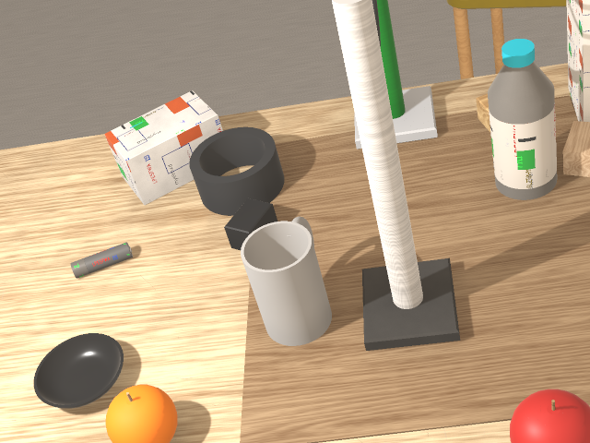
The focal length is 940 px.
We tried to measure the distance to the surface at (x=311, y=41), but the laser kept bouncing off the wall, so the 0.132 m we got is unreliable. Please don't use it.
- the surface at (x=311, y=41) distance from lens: 2.768 m
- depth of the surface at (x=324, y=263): 0.959 m
